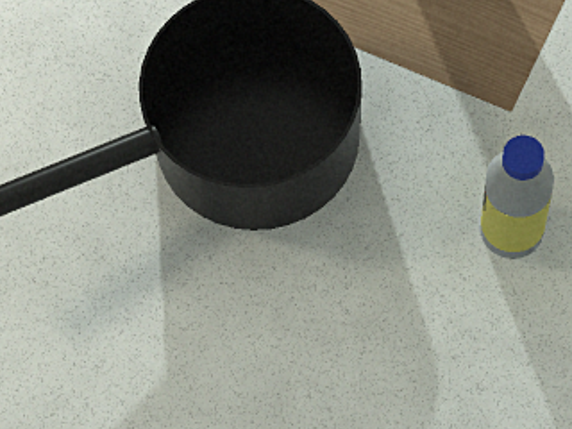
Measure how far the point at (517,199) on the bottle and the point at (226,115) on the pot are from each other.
Approximately 28 cm
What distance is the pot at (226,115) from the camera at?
Approximately 166 cm
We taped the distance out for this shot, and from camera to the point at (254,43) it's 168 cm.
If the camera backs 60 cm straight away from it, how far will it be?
228 cm
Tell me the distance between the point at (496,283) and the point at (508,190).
Approximately 12 cm
